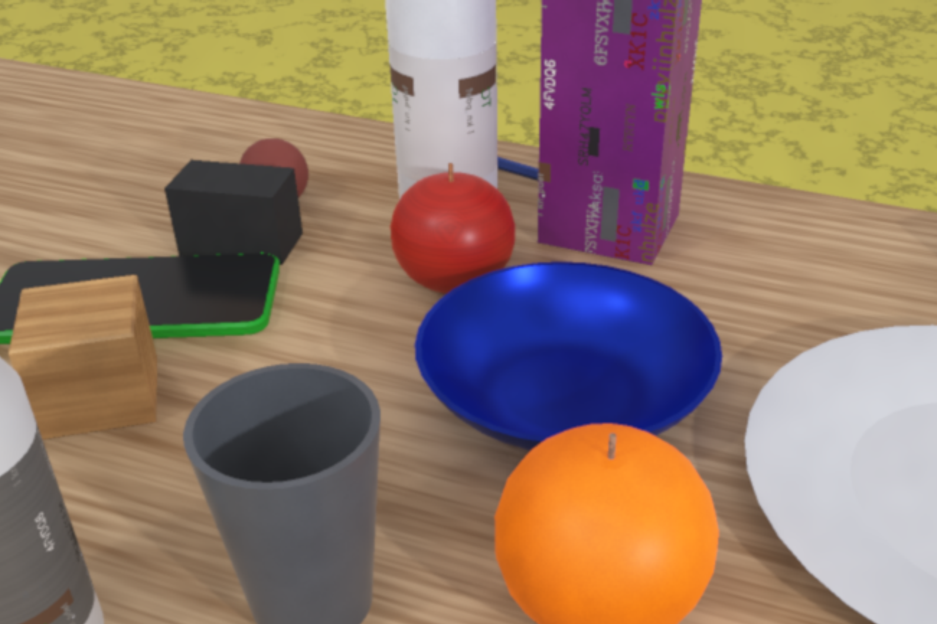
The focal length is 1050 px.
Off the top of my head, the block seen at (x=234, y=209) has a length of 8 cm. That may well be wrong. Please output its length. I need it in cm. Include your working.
Distance ≈ 60.4 cm
Endpoints: (169, 206), (300, 217)
Apparent size = sqrt((300 - 169)^2 + (217 - 206)^2) = 131 px
Actual size = distance * apparent size / focal length = 60.4 * 131 / 1050 = 7.5 cm
